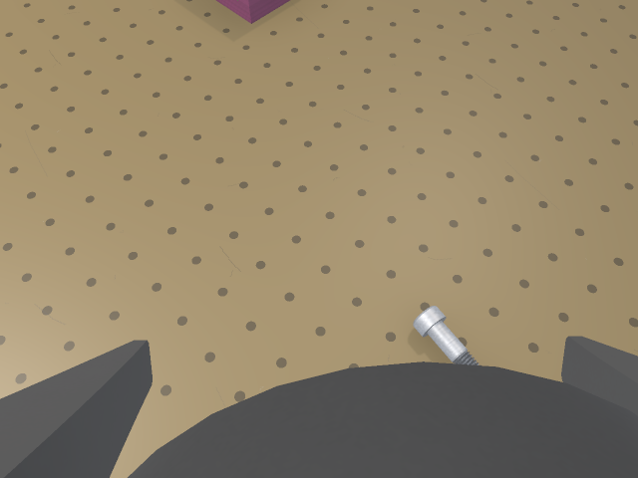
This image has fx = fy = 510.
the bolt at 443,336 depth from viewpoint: 9.8 inches
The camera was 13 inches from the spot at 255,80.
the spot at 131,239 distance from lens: 10.5 inches
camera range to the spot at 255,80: 13 inches
